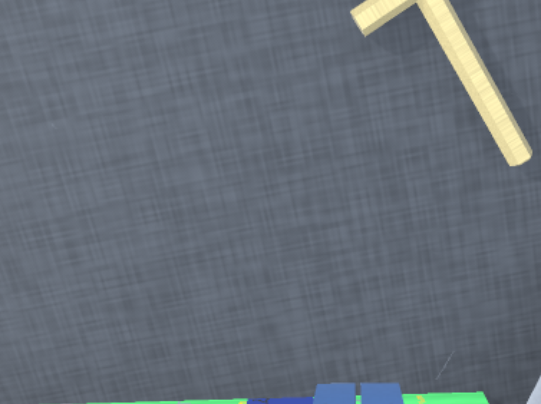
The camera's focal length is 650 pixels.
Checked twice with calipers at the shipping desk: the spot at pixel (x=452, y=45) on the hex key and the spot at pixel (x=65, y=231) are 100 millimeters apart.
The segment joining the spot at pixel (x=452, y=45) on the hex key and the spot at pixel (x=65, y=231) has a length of 100 millimeters.
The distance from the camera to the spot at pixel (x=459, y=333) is 163 millimeters.
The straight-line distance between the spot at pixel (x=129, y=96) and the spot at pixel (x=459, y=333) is 99 millimeters.
